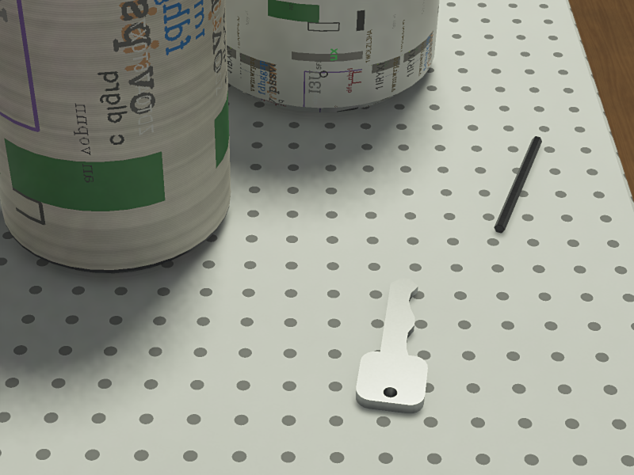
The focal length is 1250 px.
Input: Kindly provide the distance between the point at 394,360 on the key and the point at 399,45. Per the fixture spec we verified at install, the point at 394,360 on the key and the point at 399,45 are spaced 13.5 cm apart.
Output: It's 13.5 cm, as stated.
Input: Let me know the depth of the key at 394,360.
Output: 35.1 cm from the camera.
